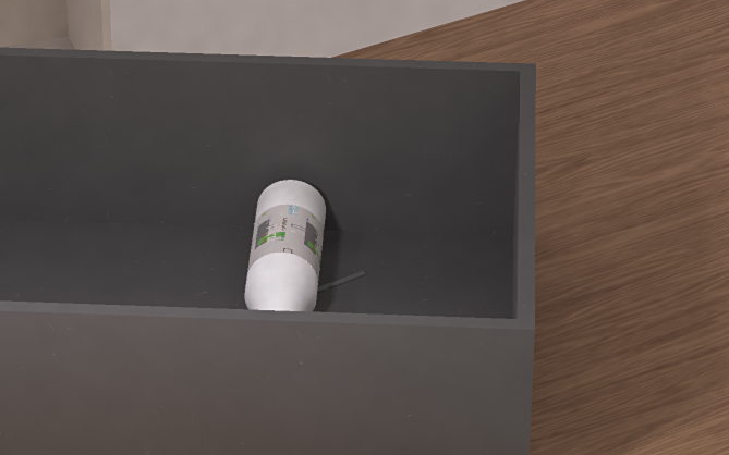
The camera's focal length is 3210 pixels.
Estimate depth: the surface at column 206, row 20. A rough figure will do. About 459 cm from the camera.
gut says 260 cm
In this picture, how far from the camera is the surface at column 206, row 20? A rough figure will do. Its depth is about 459 cm.
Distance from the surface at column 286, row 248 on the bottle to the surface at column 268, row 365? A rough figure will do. Just about 27 cm.
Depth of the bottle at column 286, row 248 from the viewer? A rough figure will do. It's 268 cm away.
